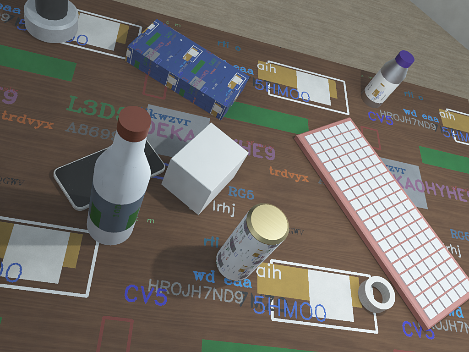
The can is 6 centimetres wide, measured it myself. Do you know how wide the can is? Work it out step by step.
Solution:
Real size = 6.0 cm (your figure)
Answer: 6.0 cm
